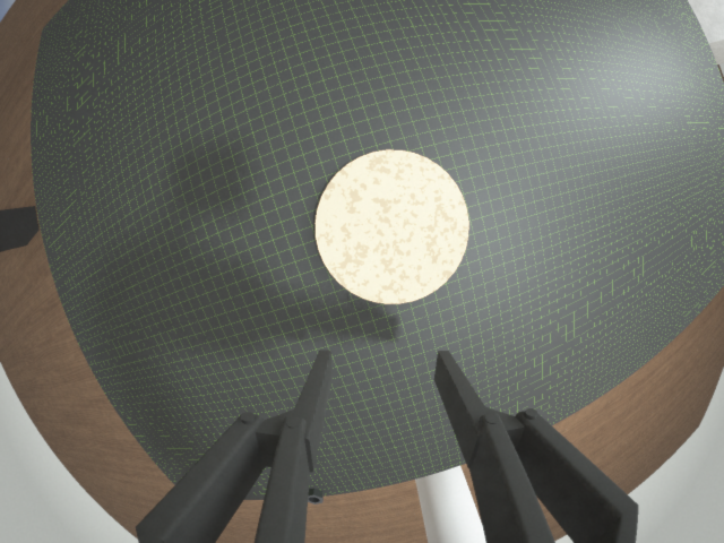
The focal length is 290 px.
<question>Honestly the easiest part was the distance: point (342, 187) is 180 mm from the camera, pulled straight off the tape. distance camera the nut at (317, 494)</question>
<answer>roughly 244 mm</answer>
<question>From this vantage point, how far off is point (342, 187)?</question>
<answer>180 mm</answer>
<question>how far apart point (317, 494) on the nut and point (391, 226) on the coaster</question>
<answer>roughly 287 mm</answer>
